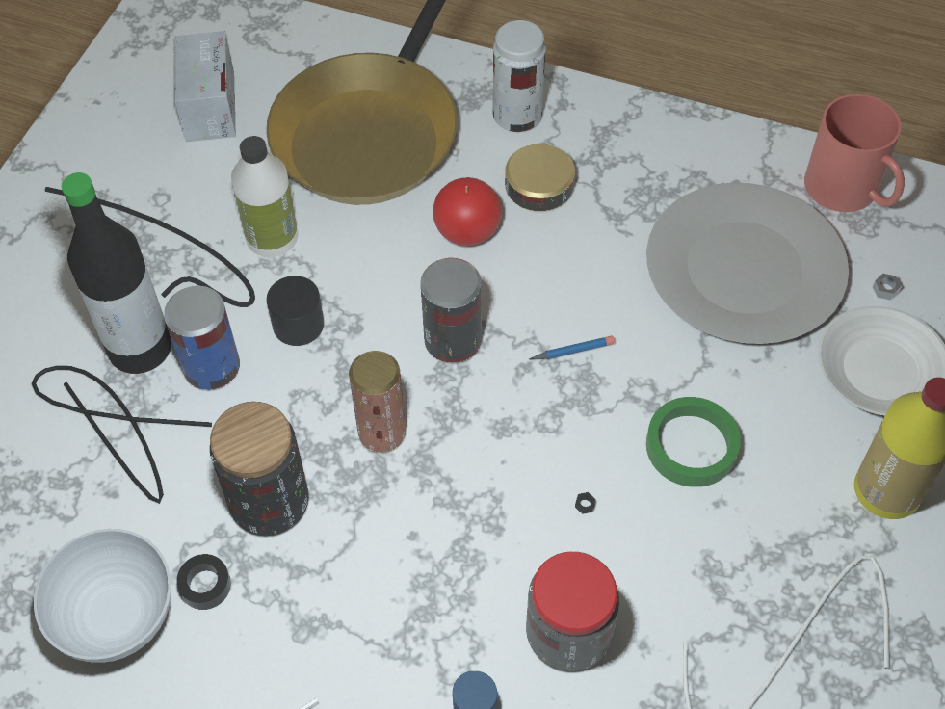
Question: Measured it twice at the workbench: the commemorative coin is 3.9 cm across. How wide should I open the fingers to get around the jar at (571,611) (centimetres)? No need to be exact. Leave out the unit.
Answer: 8

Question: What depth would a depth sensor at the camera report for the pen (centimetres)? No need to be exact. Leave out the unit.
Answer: 156

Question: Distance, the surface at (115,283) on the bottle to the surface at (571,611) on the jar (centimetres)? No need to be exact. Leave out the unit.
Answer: 57

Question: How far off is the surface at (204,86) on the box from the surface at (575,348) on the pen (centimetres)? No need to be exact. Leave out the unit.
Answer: 57

